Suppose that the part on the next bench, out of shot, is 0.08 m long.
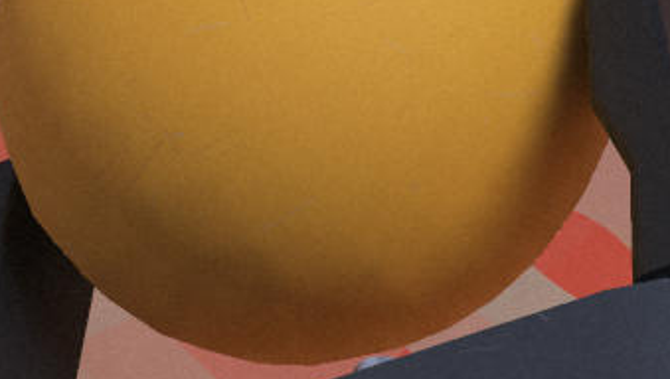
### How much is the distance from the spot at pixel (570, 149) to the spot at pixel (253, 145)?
about 0.03 m

